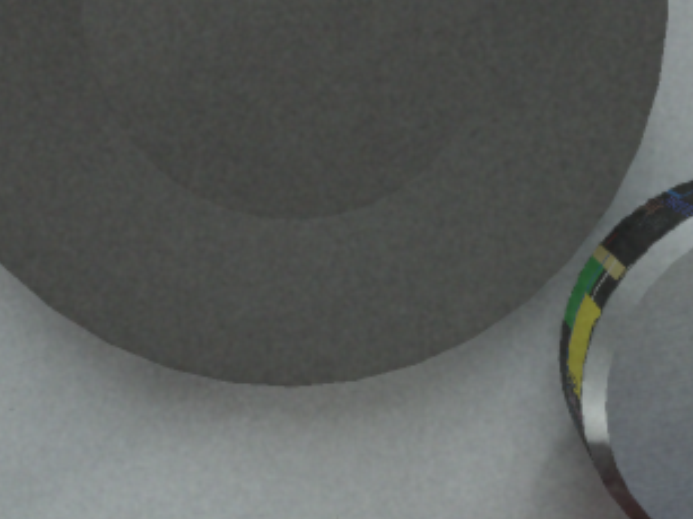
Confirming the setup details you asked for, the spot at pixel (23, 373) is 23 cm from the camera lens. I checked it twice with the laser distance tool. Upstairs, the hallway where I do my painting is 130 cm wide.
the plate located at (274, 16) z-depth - 20 cm
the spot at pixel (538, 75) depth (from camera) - 20 cm
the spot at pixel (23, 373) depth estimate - 23 cm
